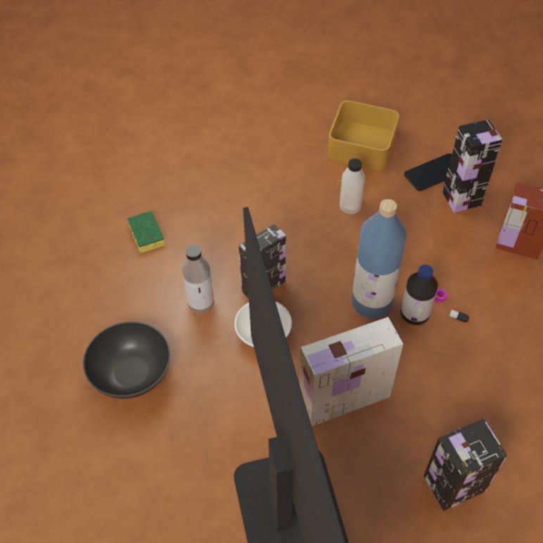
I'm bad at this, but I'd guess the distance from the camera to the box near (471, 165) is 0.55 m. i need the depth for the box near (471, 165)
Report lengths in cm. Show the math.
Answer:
Physical span ≈ 9.5 cm
Edge pixels: (450, 160), (492, 171)
Span in the image = √((492 - 450)² + (171 - 160)²) = 43 px
Focal length ≈ 760 px
Distance from the camera = focal length × physical span / span in the image = 760 × 9.5 / 43 = 167.9 cm
